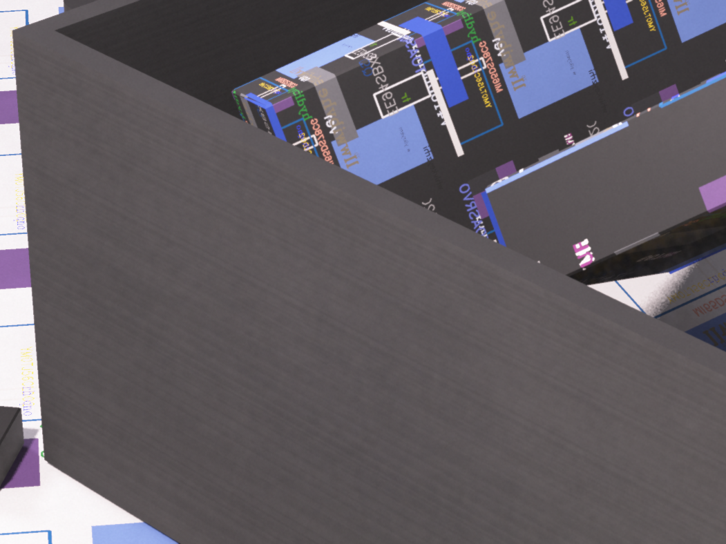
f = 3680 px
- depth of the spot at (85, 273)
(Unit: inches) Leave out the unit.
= 50
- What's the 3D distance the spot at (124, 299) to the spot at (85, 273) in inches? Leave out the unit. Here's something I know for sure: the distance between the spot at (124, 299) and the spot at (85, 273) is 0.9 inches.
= 0.9
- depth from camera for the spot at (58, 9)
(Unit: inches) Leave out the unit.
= 69.5
